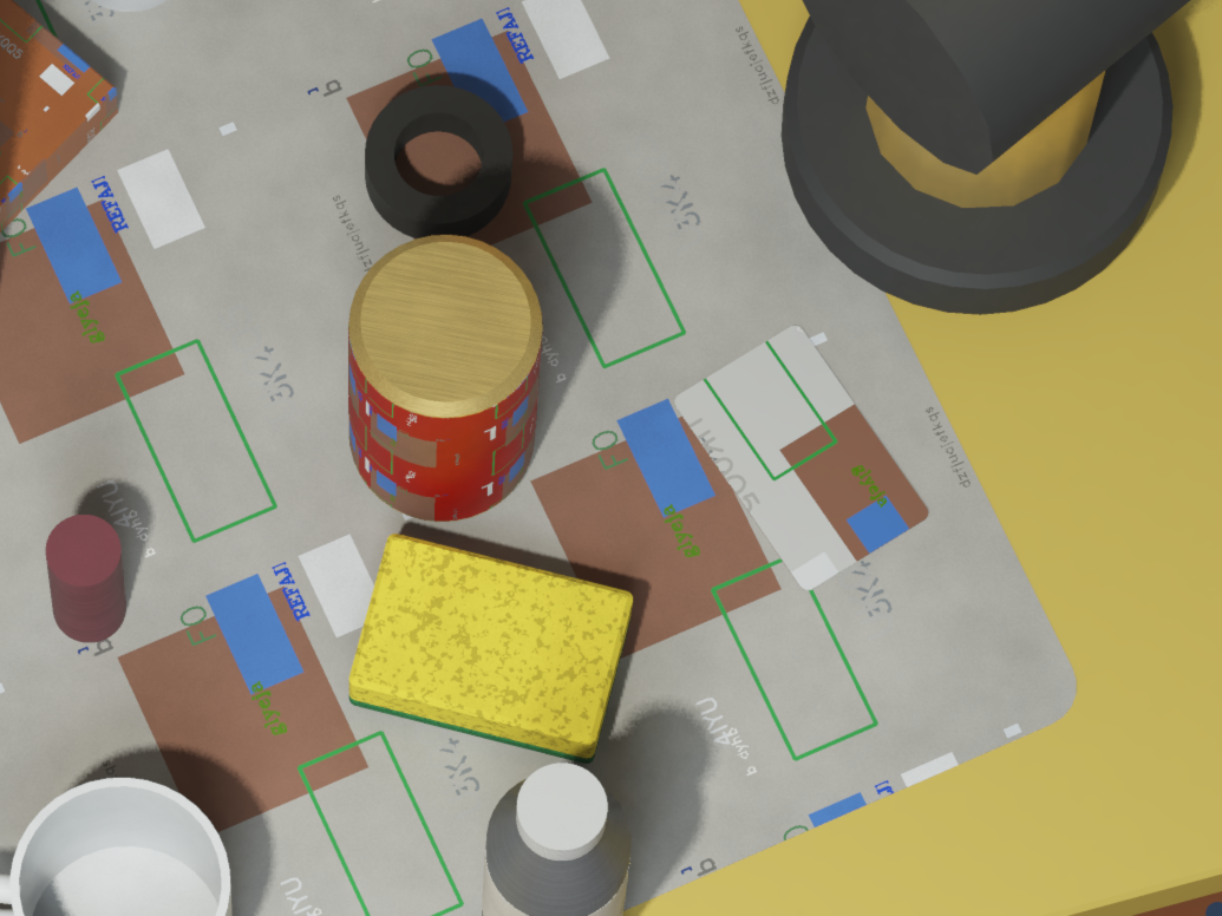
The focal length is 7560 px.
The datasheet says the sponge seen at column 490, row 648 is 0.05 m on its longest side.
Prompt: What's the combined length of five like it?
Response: 0.25 m

